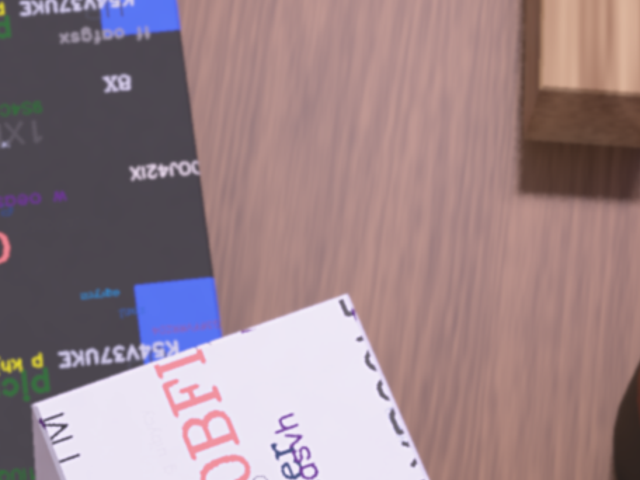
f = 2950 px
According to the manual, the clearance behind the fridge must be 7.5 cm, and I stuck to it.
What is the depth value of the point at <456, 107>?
82.3 cm.

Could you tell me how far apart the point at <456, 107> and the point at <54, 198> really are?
14.2 cm.

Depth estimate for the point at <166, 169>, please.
73.5 cm.

